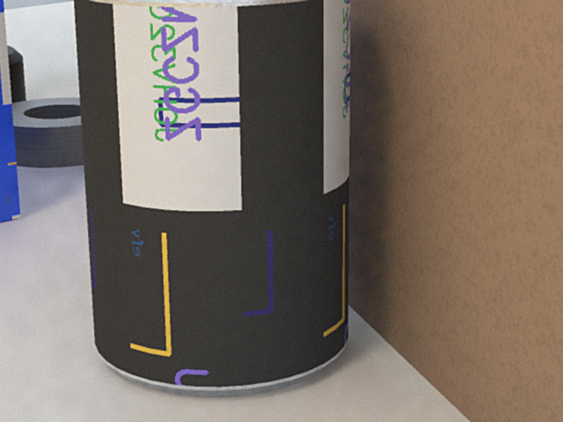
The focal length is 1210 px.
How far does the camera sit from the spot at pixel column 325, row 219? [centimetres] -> 32 cm
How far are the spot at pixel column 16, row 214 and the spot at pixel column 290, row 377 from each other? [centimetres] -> 19 cm
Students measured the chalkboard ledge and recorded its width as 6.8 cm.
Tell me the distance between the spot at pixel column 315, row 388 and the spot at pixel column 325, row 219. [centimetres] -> 4.7 cm
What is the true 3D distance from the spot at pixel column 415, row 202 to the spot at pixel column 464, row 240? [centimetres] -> 3 cm
